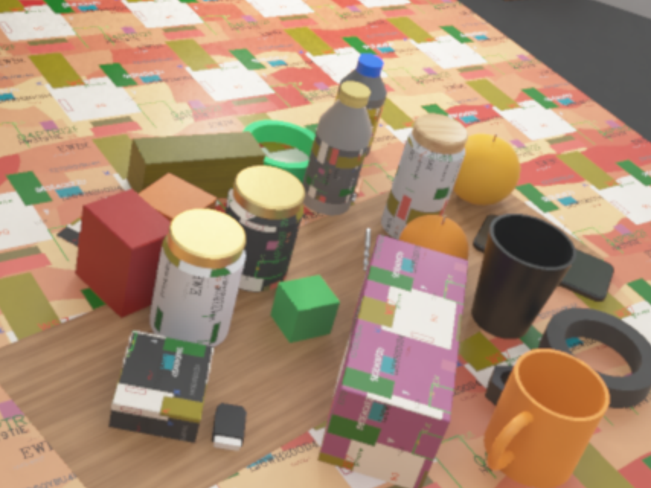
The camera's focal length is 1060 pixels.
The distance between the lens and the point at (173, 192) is 100 centimetres.
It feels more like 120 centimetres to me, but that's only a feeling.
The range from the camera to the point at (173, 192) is 100 centimetres.
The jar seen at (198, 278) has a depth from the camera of 86 centimetres.
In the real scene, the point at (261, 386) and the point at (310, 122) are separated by 45 centimetres, point to point.
